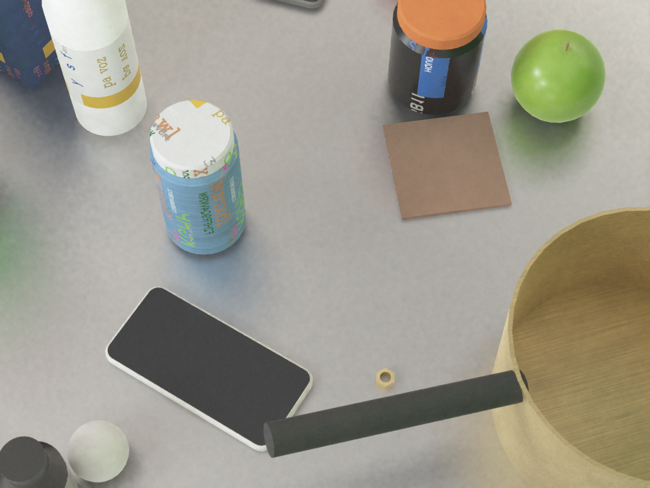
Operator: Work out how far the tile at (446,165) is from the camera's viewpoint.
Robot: approximately 98.8 centimeters
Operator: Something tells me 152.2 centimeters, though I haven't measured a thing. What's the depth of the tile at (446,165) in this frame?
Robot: approximately 98.8 centimeters
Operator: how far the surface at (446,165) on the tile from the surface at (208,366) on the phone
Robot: approximately 25.6 centimeters
